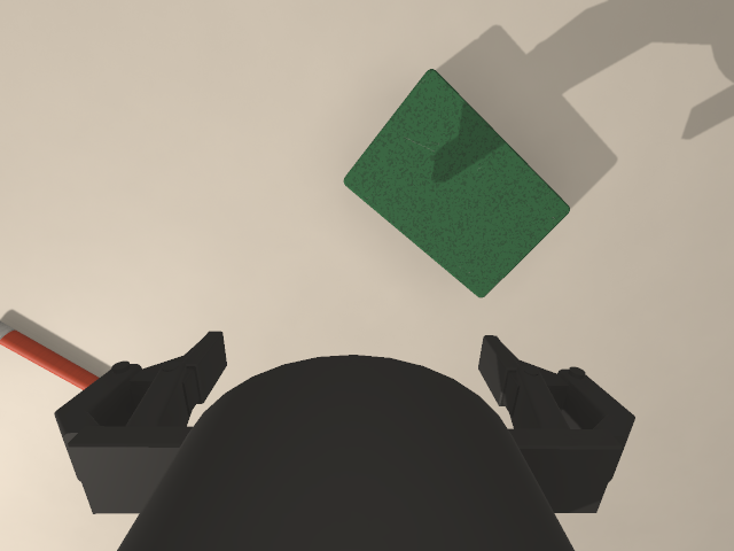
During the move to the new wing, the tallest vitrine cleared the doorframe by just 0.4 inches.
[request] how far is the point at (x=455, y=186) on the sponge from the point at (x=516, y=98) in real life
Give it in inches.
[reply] 2.8
